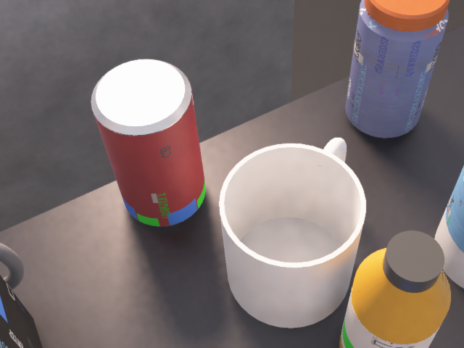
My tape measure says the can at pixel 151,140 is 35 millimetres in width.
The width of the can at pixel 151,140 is 35 millimetres.
